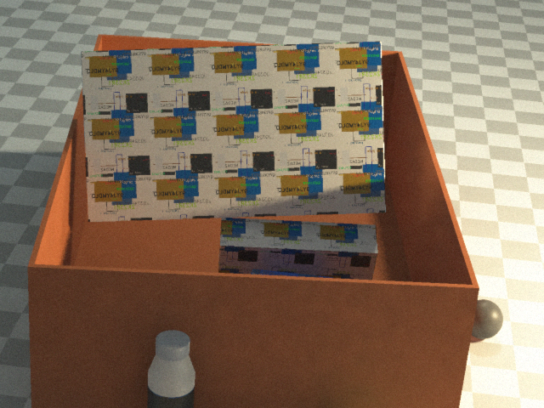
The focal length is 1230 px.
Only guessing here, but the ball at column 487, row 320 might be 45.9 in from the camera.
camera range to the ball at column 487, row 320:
51.5 in.
